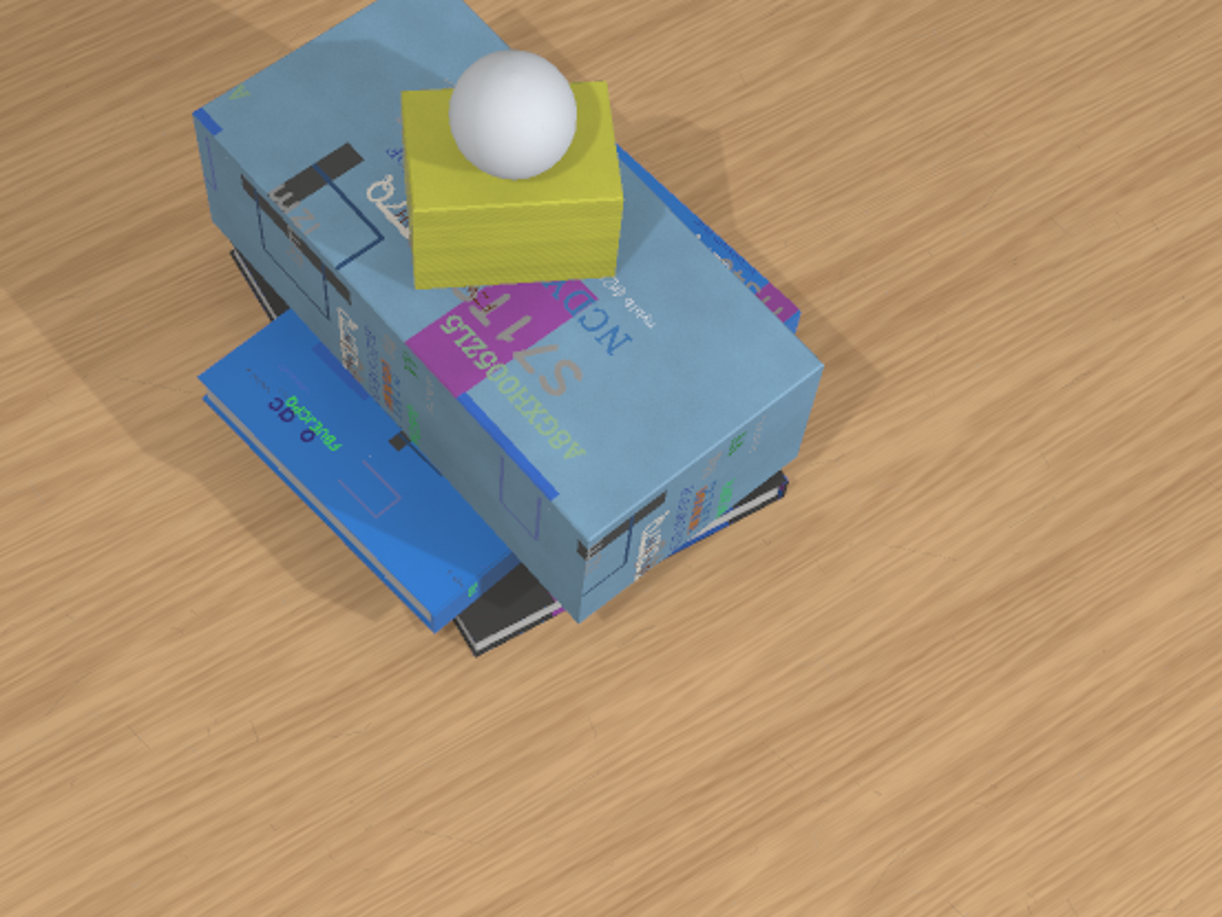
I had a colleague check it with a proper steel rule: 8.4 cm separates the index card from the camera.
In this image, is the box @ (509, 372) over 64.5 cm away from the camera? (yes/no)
Yes
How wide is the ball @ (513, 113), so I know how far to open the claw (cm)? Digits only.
4.2
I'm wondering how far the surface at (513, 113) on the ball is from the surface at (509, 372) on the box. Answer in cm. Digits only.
10.1
